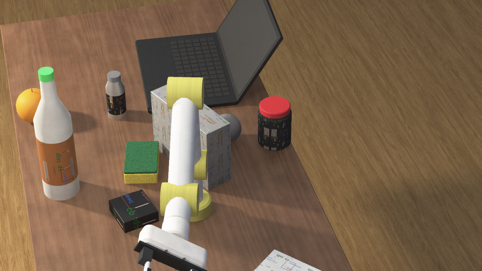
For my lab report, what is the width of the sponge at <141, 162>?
0.07 m
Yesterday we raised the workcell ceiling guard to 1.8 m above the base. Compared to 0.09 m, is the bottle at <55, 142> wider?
nope
